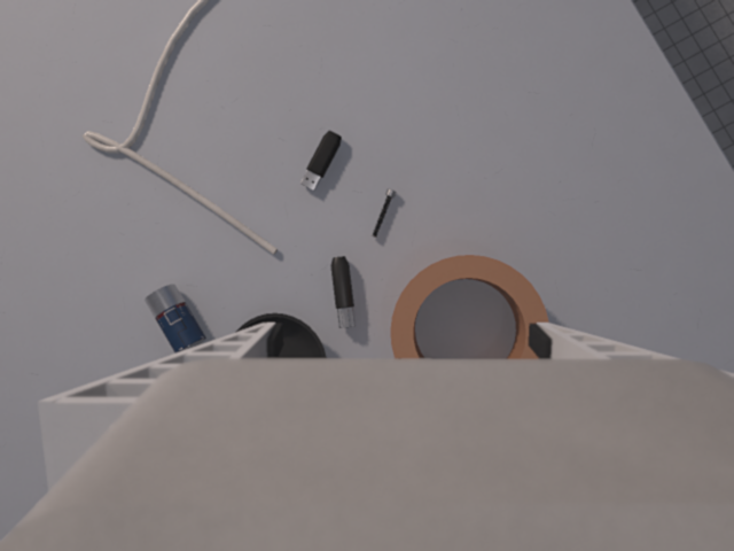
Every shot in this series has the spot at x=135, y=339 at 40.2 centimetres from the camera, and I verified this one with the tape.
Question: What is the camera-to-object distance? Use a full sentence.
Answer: The depth of the spot at x=135, y=339 is 40.2 centimetres.

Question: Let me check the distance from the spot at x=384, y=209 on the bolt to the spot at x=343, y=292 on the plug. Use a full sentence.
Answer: The vector from the spot at x=384, y=209 on the bolt to the spot at x=343, y=292 on the plug has a length of 6 centimetres.

